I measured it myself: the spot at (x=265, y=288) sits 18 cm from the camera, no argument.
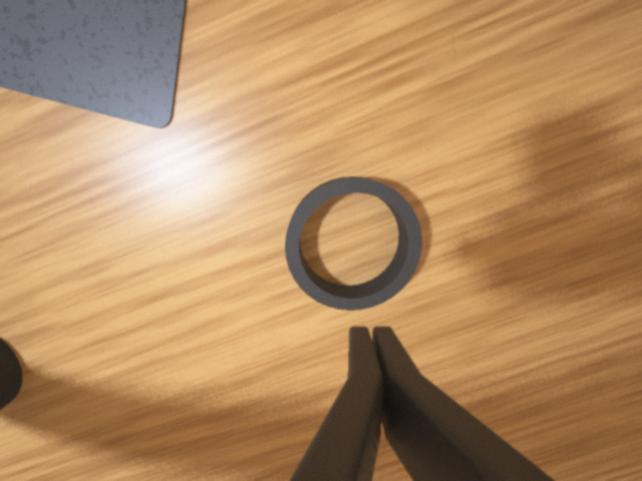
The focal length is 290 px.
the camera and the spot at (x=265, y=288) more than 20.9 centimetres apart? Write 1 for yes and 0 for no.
0

